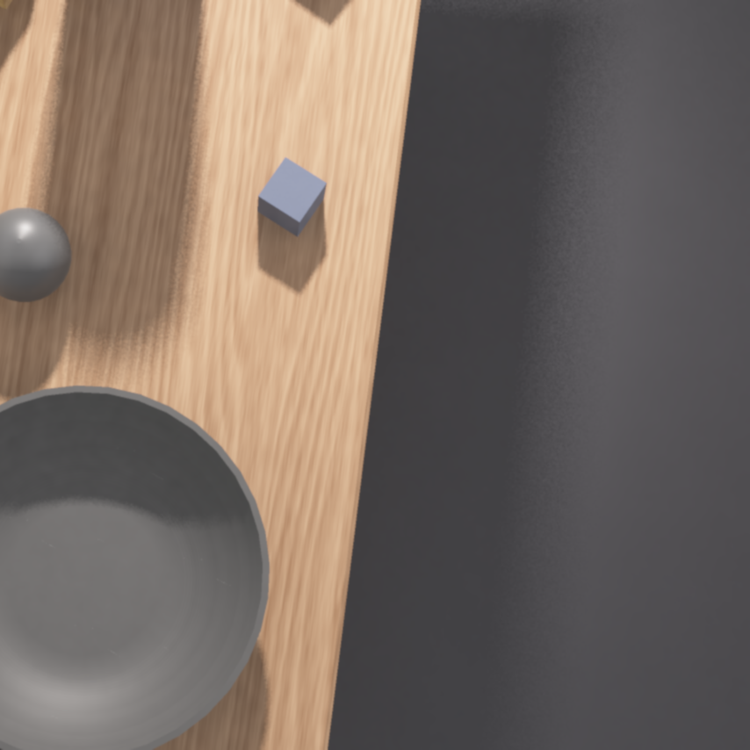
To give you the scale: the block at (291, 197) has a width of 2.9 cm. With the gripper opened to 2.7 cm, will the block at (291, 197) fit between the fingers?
no
